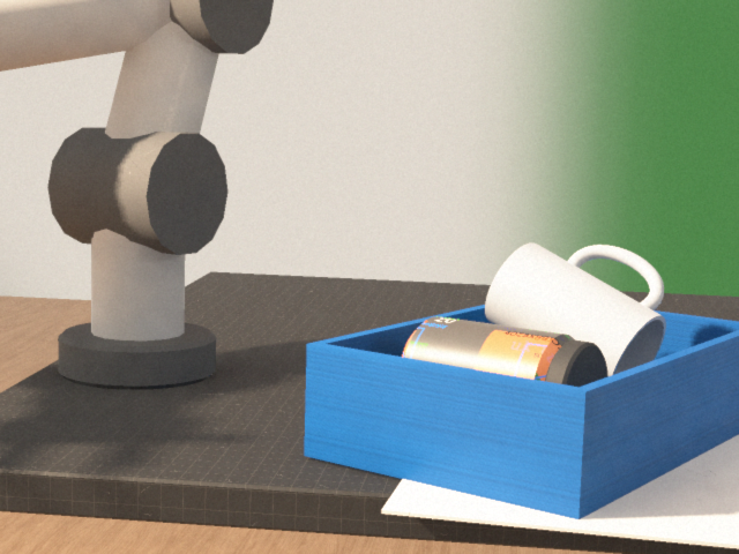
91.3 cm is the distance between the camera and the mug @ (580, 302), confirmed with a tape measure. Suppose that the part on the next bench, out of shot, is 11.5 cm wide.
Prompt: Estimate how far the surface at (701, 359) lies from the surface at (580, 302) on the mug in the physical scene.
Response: approx. 8.9 cm

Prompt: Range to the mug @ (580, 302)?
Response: 91.3 cm

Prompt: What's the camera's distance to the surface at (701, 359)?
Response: approx. 89.3 cm

